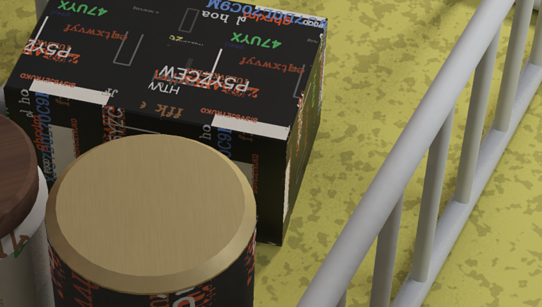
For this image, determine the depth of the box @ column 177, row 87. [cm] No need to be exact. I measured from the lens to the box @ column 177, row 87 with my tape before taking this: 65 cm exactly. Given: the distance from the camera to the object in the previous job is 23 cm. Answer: 65 cm
